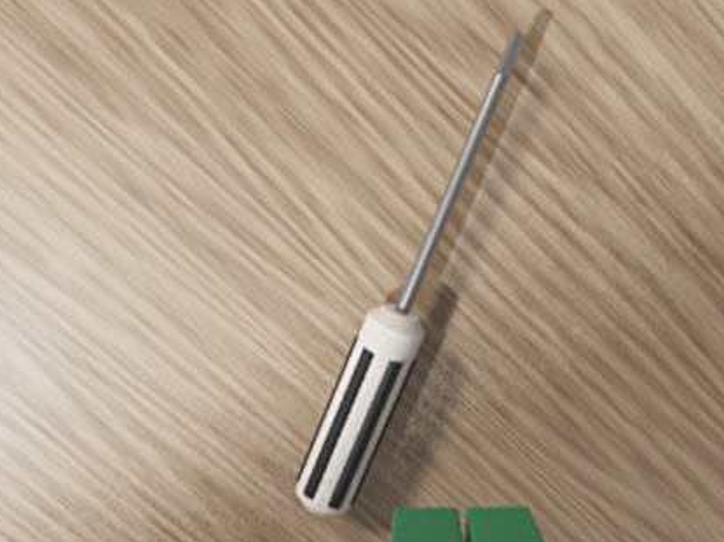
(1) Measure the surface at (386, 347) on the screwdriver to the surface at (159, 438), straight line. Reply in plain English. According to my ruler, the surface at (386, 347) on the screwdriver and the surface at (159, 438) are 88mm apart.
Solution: The straight-line distance between the surface at (386, 347) on the screwdriver and the surface at (159, 438) is 88mm.
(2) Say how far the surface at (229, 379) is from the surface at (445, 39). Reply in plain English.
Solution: The direct distance between the surface at (229, 379) and the surface at (445, 39) works out to 129mm.
